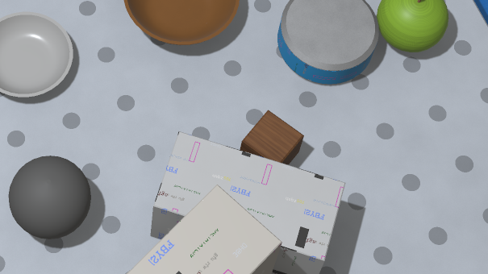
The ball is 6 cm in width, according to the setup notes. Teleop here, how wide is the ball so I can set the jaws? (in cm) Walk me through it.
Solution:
True span = 6.0 cm (as stated)
No estimate is needed, so the answer is 6.0 cm.
